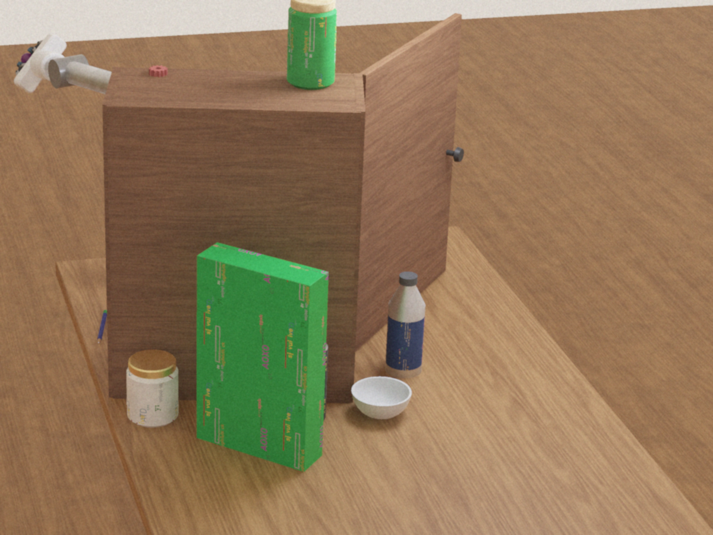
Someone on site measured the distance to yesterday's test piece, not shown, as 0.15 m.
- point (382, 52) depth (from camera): 7.5 m
